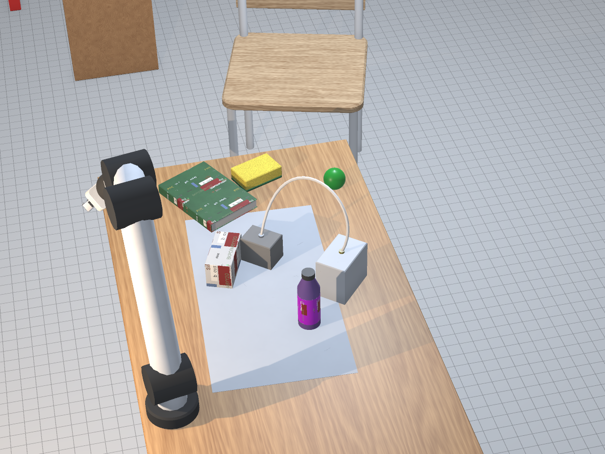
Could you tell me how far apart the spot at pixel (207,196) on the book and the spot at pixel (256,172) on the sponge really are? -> 0.15 m
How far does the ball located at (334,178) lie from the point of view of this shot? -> 3.34 m
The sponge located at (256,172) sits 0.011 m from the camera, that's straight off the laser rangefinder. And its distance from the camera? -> Roughly 3.38 m. The 0.011 m figure must have the wrong number or unit.
